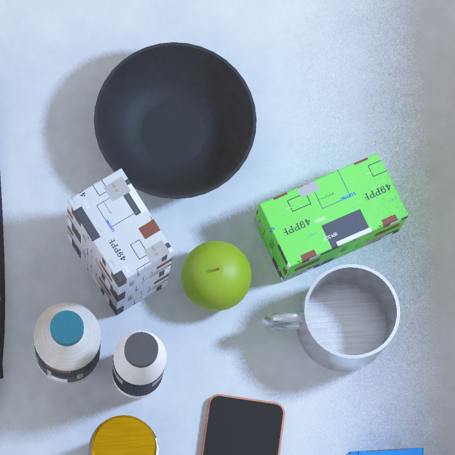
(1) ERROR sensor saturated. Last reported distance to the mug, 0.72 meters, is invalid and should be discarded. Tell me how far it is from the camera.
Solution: Roughly 2.04 meters.
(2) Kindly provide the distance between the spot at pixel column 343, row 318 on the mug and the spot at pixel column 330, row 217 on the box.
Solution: That's roughly 0.11 meters.
